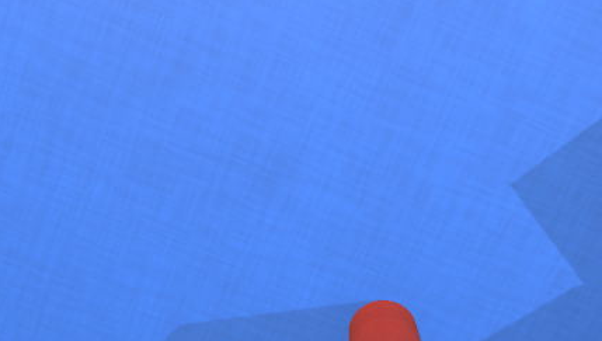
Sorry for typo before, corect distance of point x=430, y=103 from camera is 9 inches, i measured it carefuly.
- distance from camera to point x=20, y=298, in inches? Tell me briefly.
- It's 10 inches away.
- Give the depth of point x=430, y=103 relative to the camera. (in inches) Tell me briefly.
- No need to estimate: it's 9 inches.
